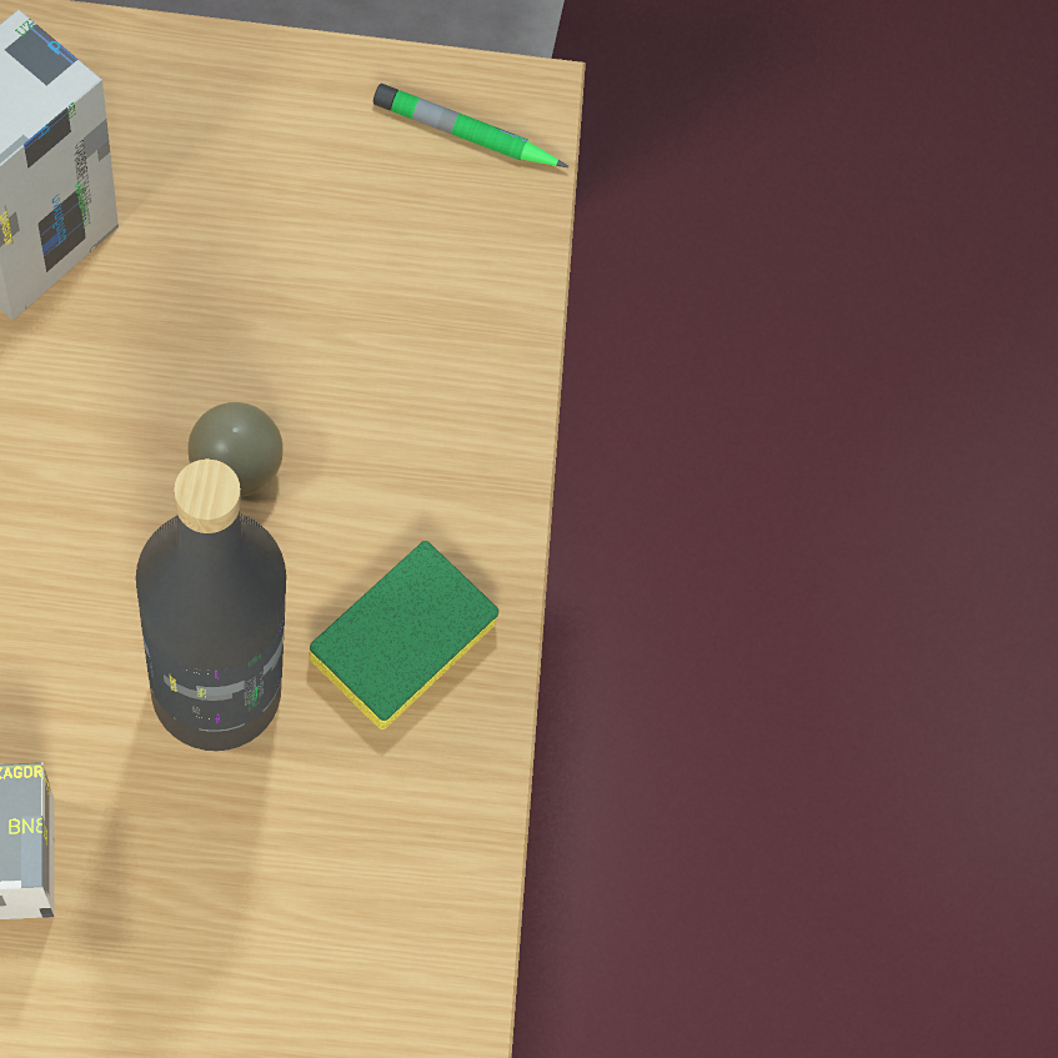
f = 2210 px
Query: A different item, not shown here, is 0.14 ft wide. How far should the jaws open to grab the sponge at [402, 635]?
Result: 0.2 ft
